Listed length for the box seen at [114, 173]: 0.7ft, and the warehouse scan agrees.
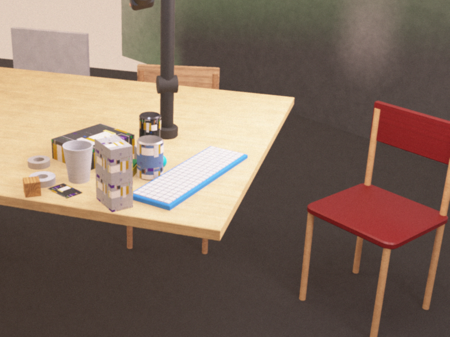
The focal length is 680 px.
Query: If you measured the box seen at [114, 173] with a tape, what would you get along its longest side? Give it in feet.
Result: I'll go with the given 0.7ft.
